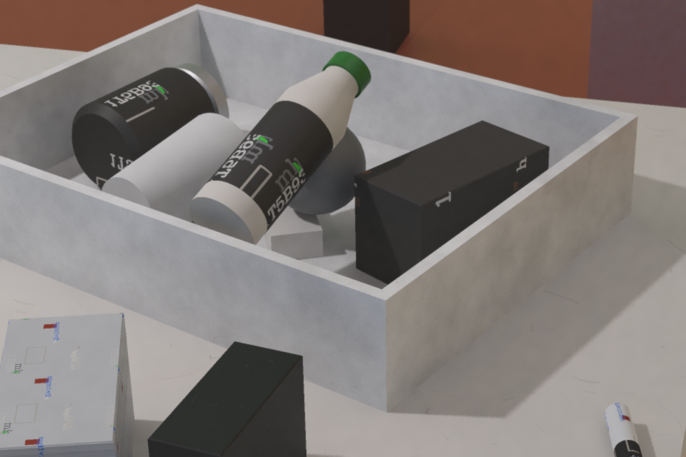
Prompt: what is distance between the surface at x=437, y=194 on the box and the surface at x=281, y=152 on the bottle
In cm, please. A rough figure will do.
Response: 10

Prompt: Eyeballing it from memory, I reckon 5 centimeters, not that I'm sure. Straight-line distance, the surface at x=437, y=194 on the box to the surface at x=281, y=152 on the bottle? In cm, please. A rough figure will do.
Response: 10

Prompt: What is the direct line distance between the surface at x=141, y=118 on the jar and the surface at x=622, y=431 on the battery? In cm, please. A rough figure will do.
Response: 44

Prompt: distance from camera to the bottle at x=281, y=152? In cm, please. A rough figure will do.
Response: 98

